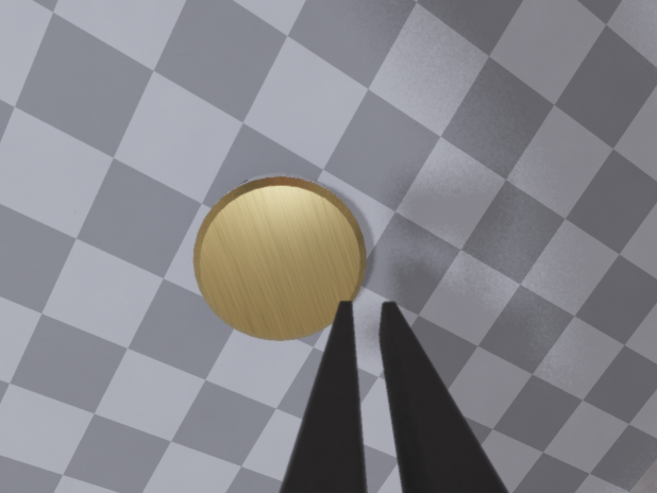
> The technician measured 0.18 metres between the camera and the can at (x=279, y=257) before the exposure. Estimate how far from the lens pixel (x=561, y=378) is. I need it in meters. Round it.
0.26 metres
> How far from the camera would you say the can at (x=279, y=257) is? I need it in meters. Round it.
0.18 metres
